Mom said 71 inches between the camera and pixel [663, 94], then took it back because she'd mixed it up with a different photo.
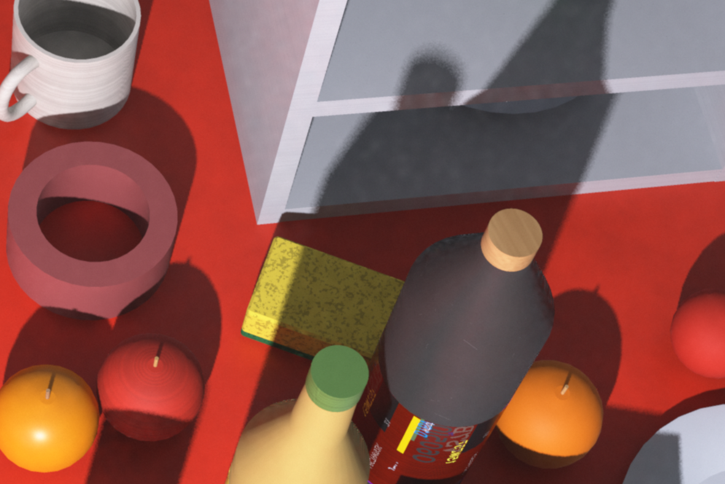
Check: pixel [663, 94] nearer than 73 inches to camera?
Yes.

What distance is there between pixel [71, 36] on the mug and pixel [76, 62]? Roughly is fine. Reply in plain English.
My estimate is 4 inches.

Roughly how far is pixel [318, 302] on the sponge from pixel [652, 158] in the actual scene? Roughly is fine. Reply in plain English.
The distance is about 12 inches.

